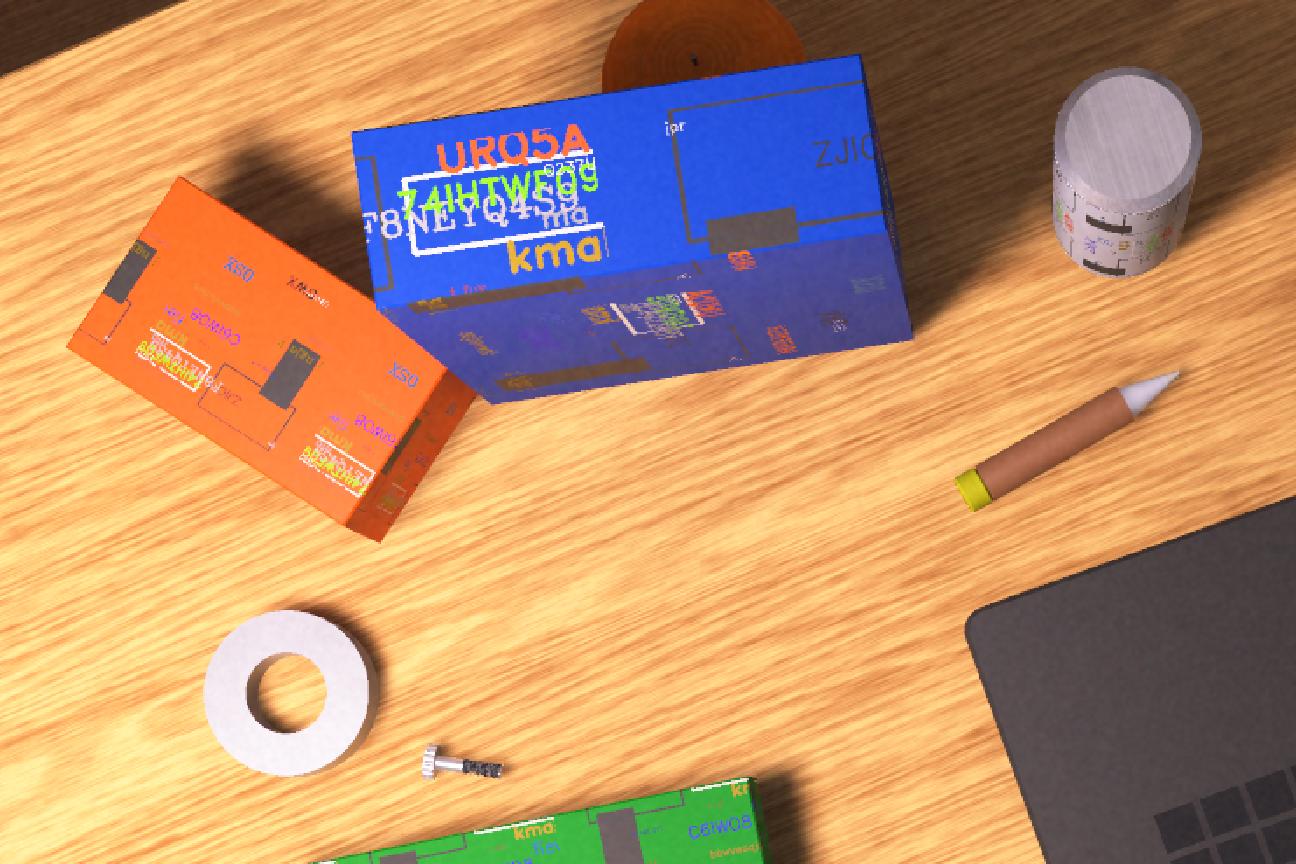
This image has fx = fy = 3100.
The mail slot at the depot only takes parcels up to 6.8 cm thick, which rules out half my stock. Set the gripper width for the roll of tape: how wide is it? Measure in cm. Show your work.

Depth ≈ 121.4 cm
Endpoints: (205, 693), (378, 693)
Span in pixels = 378 - 205 = 173 px
True span = depth × span in pixels / focal length = 121.4 × 173 / 3100 = 6.8 cm
